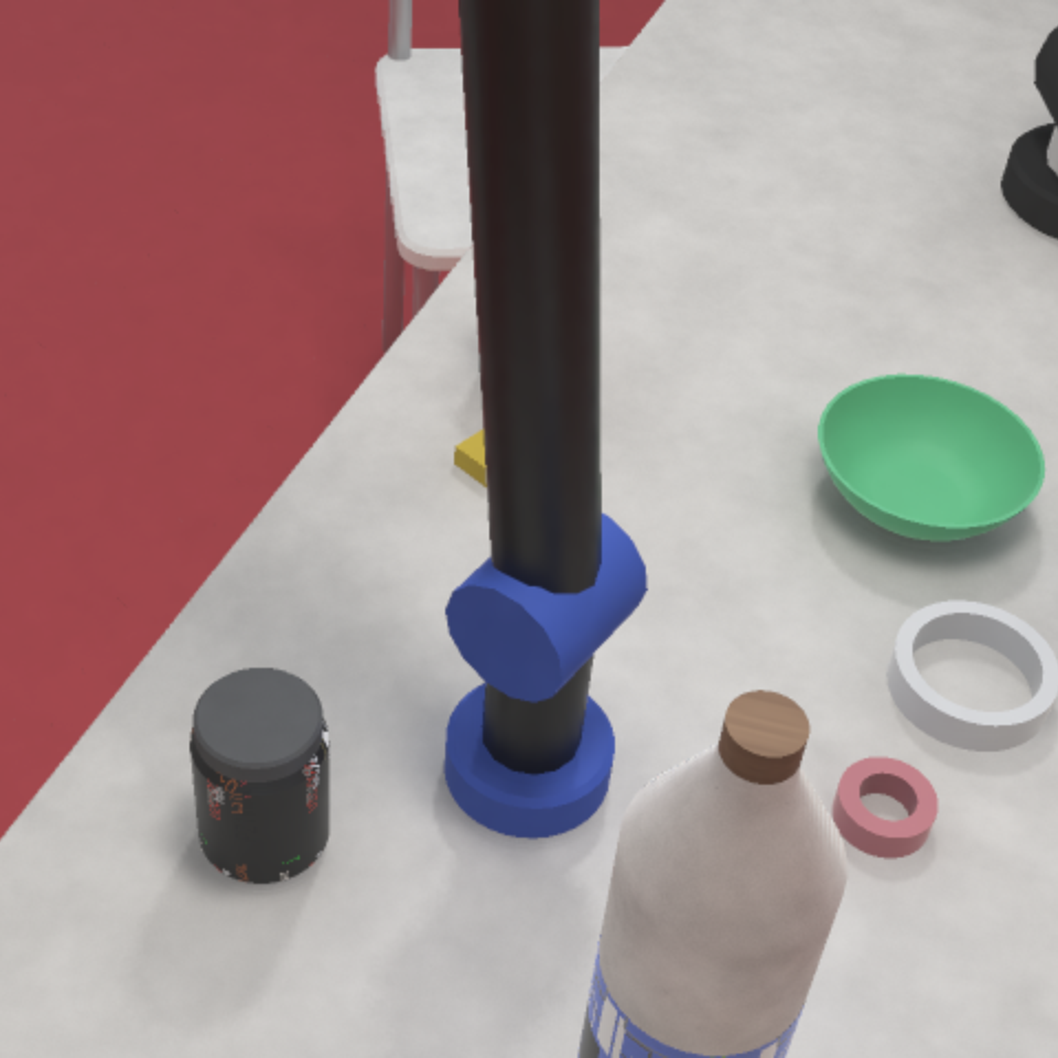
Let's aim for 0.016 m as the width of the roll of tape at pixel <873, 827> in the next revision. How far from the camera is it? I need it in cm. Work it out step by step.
Real size ≈ 5.3 cm
Endpoints: (836, 791), (932, 823)
Apparent size = √((932 - 836)² + (823 - 791)²) = 101 px
Focal length ≈ 1780 px
Distance = focal length × real size / apparent size = 1780 × 5.3 / 101 = 93.4 cm
